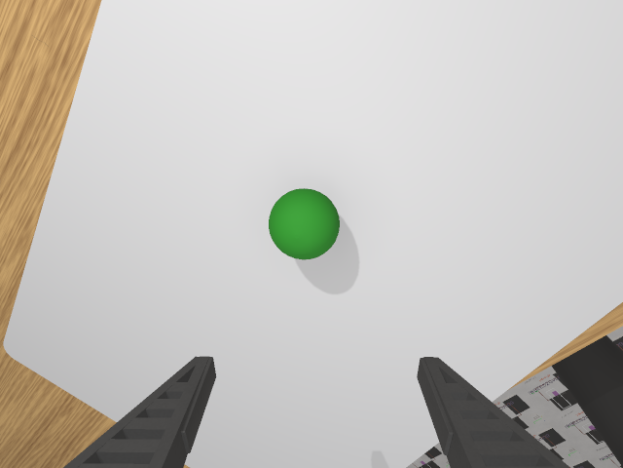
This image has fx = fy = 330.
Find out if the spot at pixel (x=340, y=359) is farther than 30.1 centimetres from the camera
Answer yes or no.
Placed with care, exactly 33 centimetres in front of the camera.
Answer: yes
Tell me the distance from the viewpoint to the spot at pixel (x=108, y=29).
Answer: 26 centimetres
